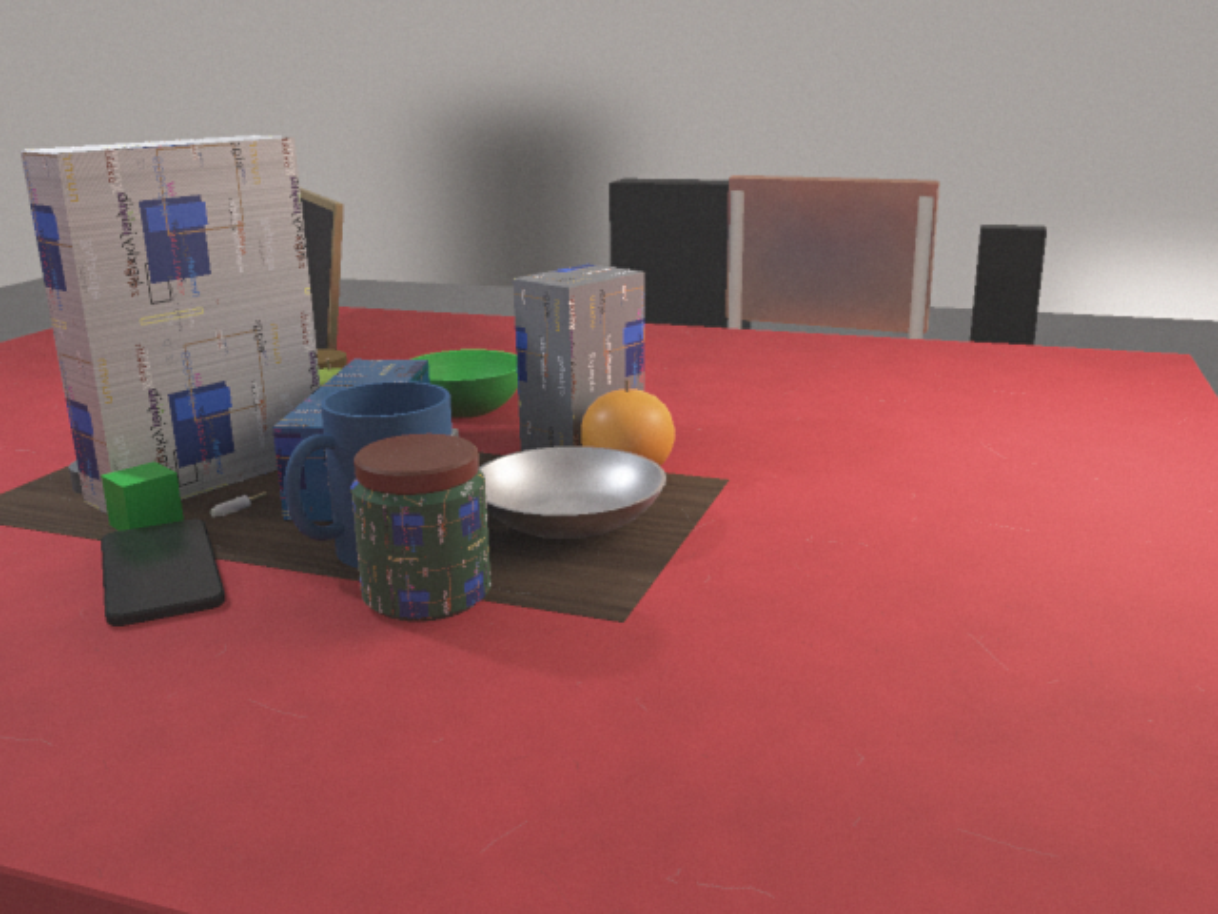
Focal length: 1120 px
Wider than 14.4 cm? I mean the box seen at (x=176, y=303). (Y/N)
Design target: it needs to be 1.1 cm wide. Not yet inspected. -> Y
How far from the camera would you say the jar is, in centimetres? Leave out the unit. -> 67.3
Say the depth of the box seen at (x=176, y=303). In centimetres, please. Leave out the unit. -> 86.6
